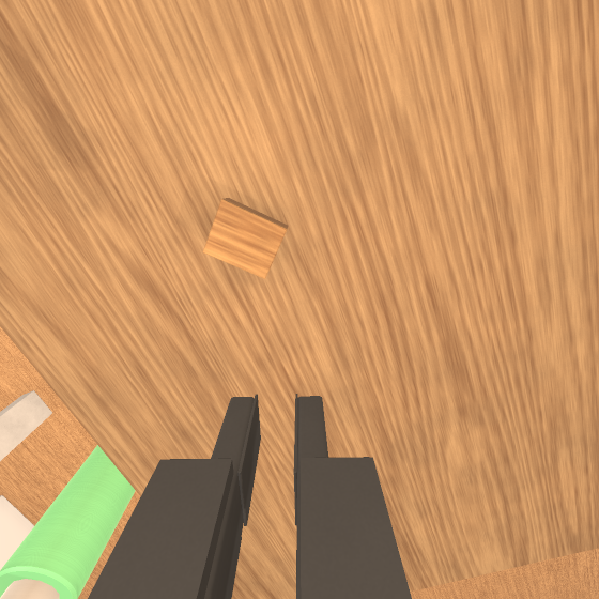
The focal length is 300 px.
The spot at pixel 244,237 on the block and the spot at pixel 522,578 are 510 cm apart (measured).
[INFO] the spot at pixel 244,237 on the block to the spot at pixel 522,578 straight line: 510 cm
